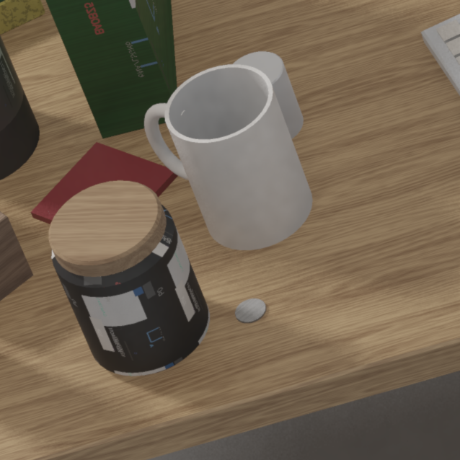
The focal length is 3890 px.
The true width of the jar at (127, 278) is 0.09 meters.
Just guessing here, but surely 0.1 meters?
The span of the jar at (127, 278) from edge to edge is 0.09 meters.
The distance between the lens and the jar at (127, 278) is 2.6 meters.
